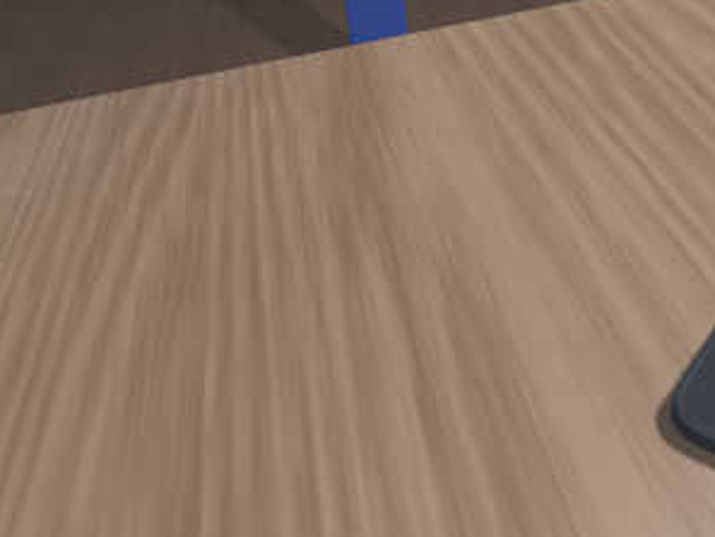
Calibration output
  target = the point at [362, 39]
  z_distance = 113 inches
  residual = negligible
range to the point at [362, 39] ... 113 inches
